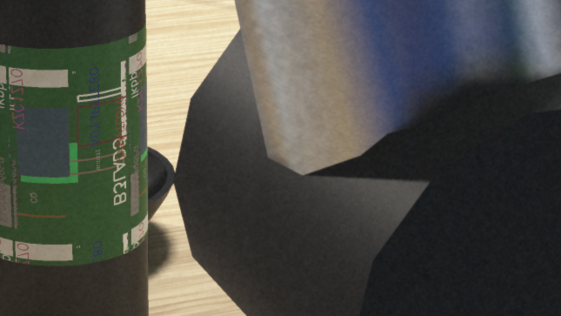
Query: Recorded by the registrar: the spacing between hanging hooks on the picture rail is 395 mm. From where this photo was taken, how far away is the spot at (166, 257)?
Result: 743 mm, roughly.
